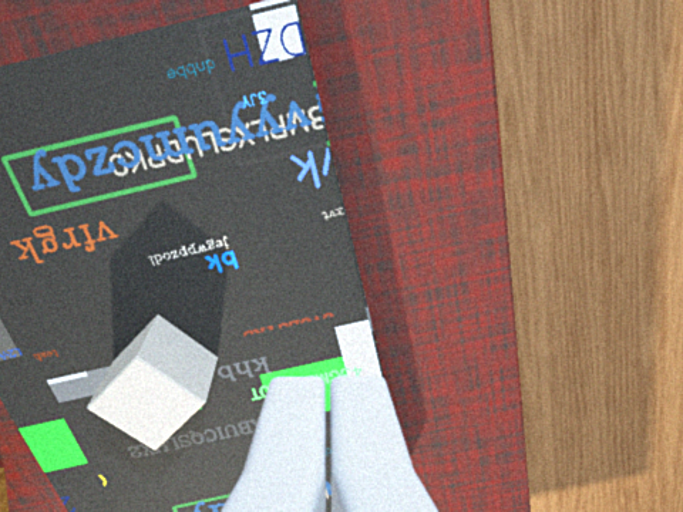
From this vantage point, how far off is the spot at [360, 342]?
0.24 m

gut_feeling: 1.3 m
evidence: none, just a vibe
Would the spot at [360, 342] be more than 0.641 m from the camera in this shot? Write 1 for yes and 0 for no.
0

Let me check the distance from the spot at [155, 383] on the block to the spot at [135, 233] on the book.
0.059 m

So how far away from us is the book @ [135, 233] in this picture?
0.213 m

